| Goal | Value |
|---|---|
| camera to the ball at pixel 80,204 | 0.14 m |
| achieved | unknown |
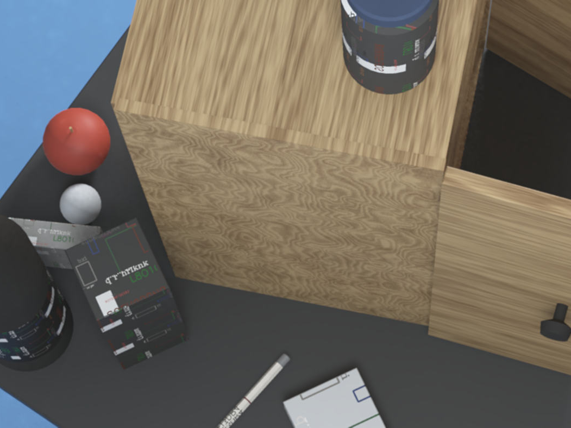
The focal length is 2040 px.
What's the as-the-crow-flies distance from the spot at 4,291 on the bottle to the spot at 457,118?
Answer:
0.41 m.
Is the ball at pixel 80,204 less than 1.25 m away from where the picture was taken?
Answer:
No.
